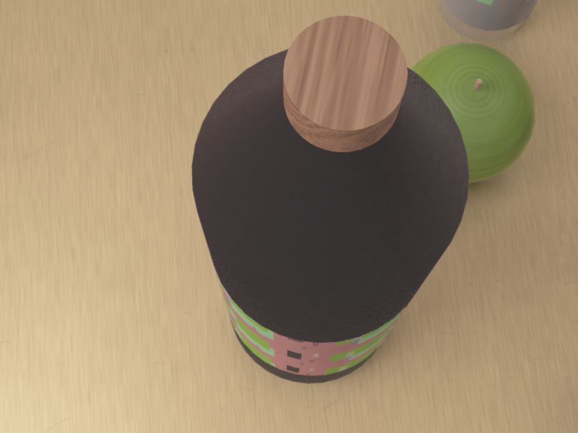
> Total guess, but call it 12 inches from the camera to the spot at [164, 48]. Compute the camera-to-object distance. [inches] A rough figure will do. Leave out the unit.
23
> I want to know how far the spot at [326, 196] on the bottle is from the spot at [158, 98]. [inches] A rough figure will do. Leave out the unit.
13
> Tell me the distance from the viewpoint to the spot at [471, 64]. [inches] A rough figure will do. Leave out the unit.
20
